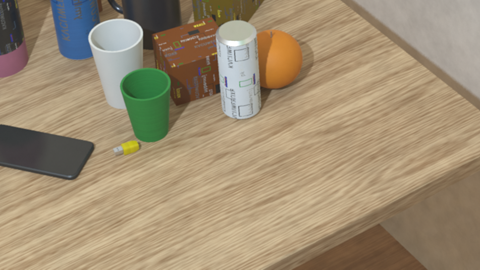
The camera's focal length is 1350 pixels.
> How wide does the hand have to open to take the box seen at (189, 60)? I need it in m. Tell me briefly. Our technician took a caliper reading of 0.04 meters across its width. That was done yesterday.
0.04 meters
